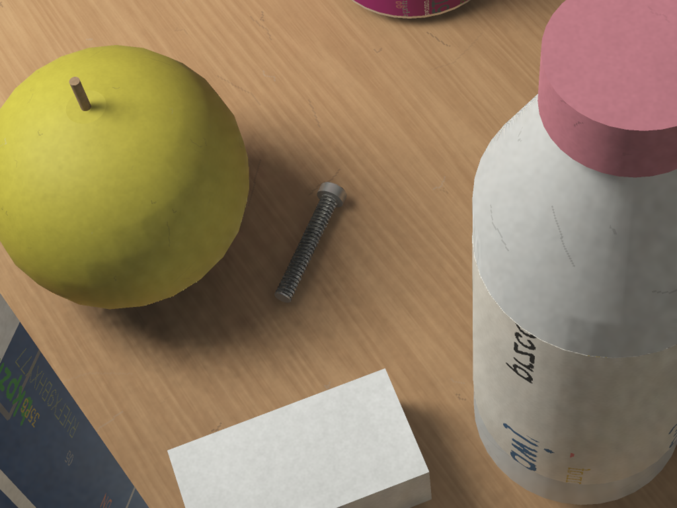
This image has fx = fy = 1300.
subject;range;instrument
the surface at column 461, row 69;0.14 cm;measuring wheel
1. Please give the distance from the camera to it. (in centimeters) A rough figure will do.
Roughly 38 cm. The 0.14 cm figure must have the wrong number or unit.
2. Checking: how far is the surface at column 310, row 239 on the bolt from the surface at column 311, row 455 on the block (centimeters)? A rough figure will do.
7 cm.
